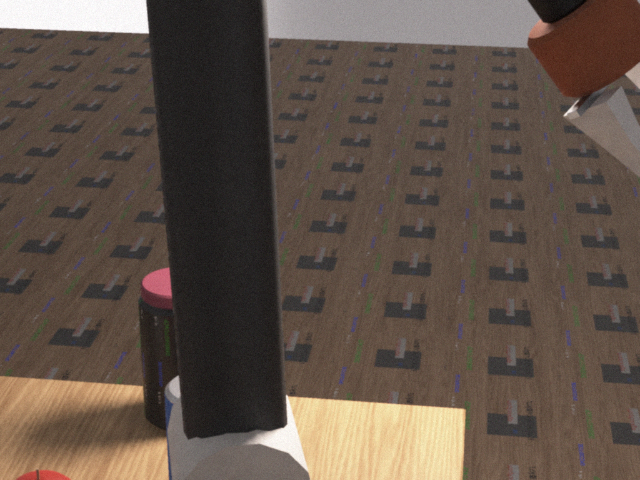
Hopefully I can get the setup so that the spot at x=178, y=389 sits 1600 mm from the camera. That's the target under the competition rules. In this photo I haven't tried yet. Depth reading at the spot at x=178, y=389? 1126 mm
